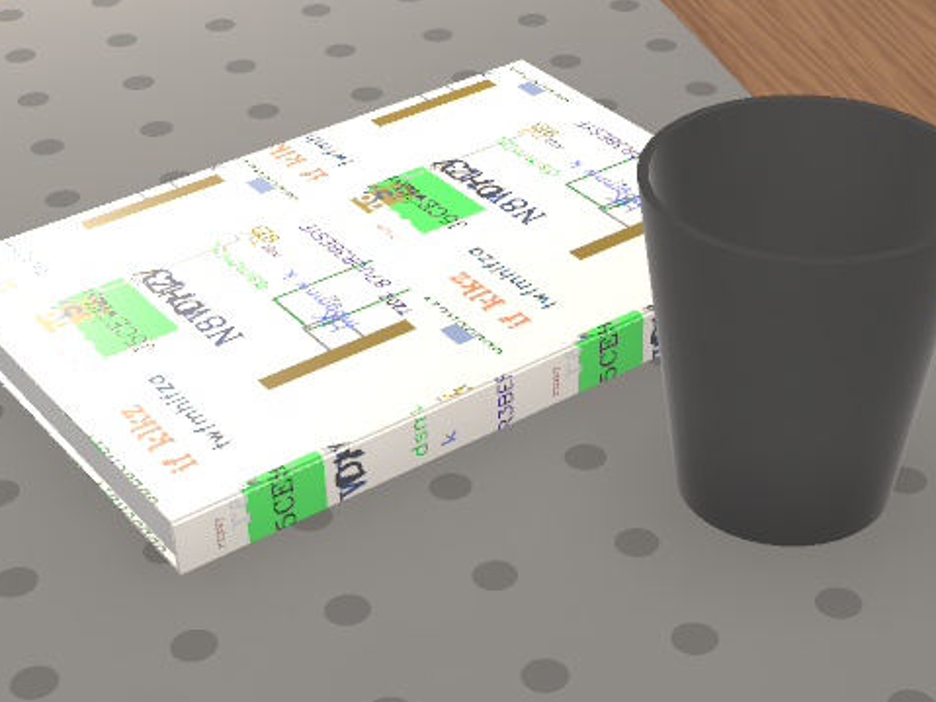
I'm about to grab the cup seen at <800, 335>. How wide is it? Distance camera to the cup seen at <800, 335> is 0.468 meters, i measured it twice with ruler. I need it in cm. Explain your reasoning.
Depth = 46.8 cm, as given
Edges: (649, 271), (932, 359)
Size in pixels = sqrt((932 - 649)^2 + (359 - 271)^2) = 296 px
Focal length ≈ 1930 px
True size = depth * size in pixels / focal length = 46.8 * 296 / 1930 = 7.2 cm
